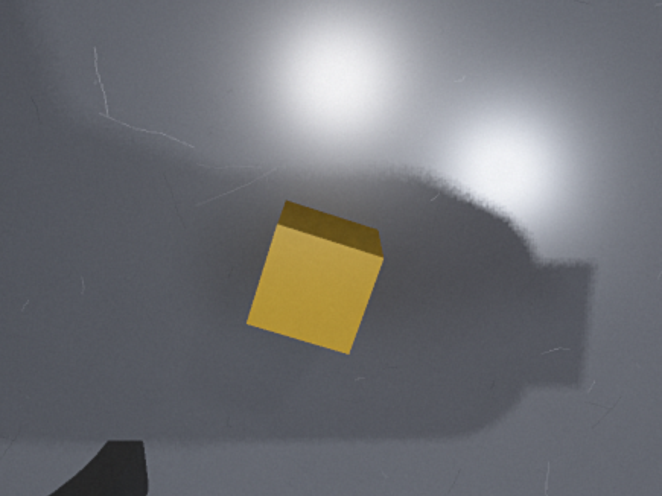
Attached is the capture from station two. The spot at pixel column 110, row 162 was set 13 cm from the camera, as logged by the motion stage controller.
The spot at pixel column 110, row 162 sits 13 cm from the camera.
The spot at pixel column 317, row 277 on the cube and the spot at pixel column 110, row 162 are 4.6 cm apart.
